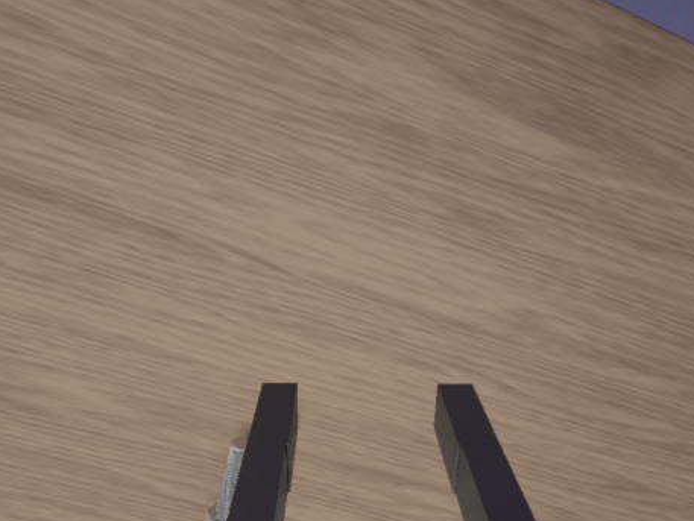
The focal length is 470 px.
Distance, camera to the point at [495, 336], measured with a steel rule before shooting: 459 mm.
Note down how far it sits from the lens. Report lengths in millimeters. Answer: 459
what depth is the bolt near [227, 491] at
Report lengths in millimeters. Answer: 456
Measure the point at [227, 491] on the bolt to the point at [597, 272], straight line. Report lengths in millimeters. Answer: 410
